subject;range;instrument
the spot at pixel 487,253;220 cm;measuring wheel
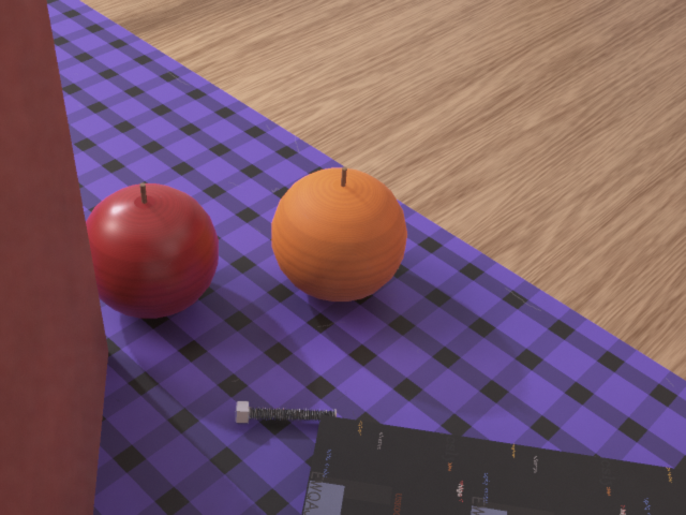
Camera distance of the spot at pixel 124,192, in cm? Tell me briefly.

The camera is 54.8 cm from the spot at pixel 124,192.

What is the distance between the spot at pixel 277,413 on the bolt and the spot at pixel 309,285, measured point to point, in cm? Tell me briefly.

Straight line: 8.9 cm.

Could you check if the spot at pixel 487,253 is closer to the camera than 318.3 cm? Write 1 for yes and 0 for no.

1

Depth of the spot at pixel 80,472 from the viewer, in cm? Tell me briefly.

The camera is 43.9 cm from the spot at pixel 80,472.

